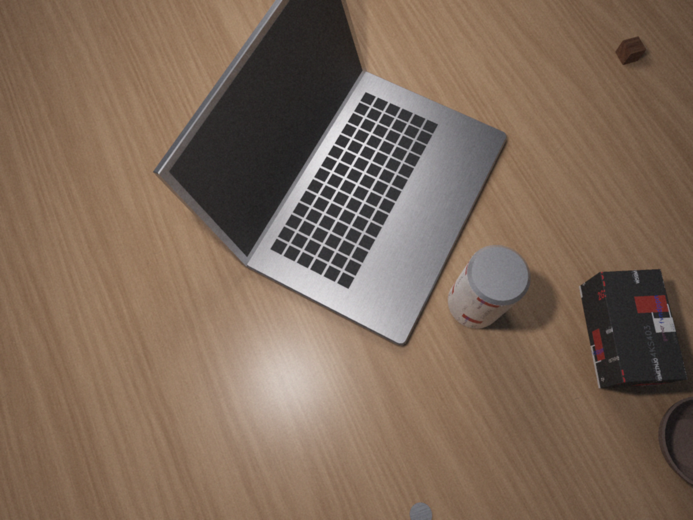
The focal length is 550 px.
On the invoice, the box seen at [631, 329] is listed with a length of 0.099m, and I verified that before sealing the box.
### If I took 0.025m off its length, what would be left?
0.074m

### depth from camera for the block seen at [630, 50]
about 0.606m

